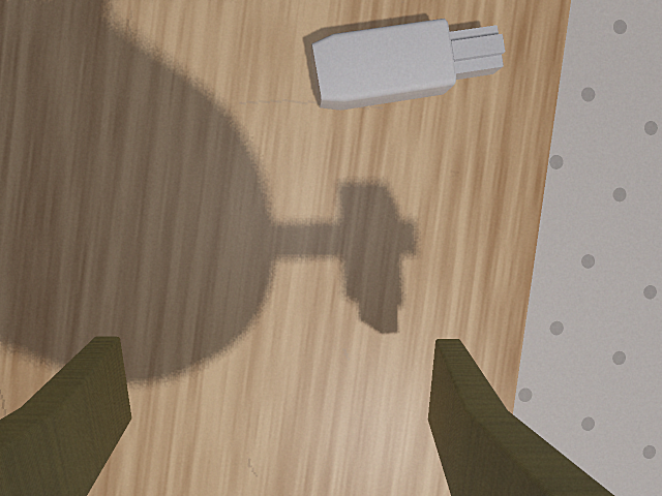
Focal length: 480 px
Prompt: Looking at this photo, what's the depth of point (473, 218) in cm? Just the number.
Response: 14.6

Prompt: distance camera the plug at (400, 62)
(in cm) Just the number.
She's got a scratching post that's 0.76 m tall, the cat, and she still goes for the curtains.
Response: 13

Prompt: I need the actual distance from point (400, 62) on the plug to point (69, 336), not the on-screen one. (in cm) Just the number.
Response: 12

